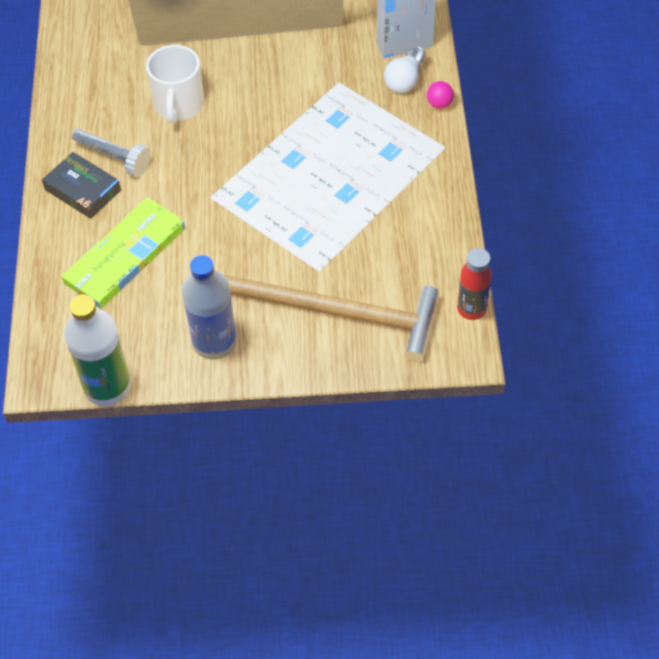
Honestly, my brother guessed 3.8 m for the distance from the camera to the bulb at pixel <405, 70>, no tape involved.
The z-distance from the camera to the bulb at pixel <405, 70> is 2.02 m.
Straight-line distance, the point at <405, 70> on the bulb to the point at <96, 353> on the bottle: 0.69 m.
